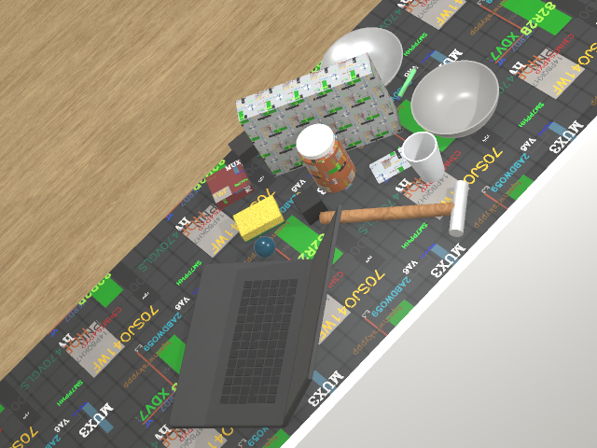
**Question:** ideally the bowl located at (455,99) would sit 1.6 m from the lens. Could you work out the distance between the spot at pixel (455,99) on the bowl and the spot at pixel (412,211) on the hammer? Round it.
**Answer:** 0.3 m

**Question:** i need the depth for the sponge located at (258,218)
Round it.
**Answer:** 3.3 m

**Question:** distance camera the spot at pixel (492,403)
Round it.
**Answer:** 3.1 m

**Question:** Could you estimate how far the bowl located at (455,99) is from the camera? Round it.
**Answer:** 3.3 m

